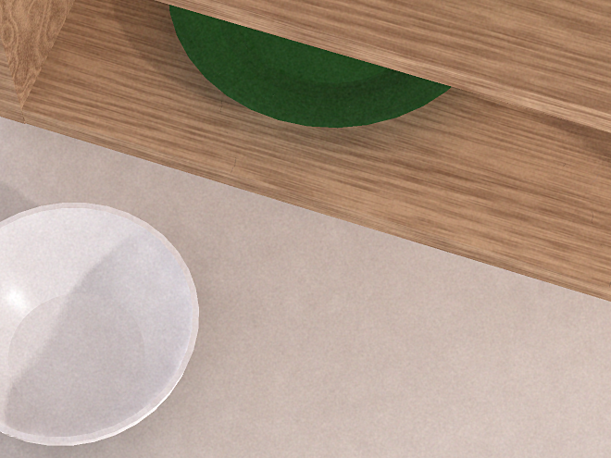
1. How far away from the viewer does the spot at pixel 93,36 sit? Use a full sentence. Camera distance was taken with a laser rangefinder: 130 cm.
In camera coordinates, the spot at pixel 93,36 has a depth of 130 cm.
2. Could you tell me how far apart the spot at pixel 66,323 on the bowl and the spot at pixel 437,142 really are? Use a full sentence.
Taking depth into account, the spot at pixel 66,323 on the bowl and the spot at pixel 437,142 are 26.4 cm apart.
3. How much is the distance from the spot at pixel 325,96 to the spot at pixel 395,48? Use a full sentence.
As the crow flies, the spot at pixel 325,96 to the spot at pixel 395,48 is 20.2 cm.
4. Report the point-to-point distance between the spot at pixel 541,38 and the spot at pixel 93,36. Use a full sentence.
Measured in 3D, the distance from the spot at pixel 541,38 to the spot at pixel 93,36 is 36 cm.
